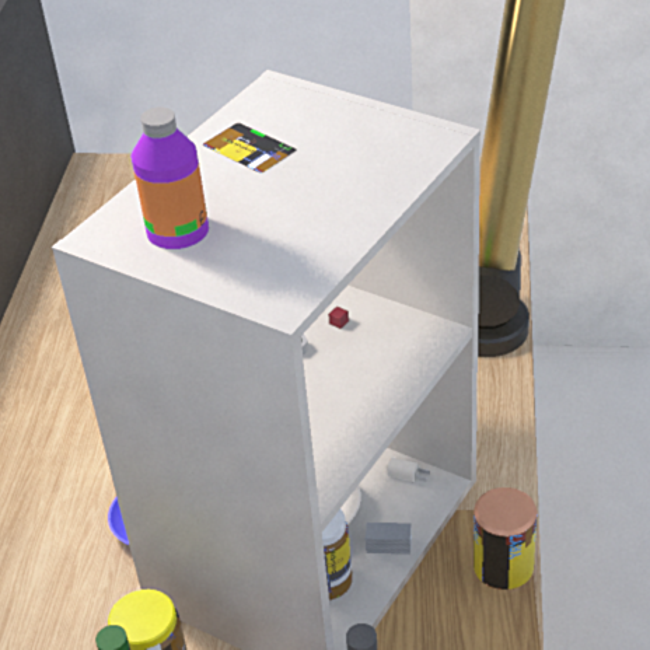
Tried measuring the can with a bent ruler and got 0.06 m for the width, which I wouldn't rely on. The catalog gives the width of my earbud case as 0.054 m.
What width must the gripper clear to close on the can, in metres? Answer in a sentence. Edge to edge, the can spans 0.07 m.
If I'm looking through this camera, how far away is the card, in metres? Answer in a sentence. In camera coordinates, the card has a depth of 1.34 m.
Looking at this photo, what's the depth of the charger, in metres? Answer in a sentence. The depth of the charger is 1.69 m.
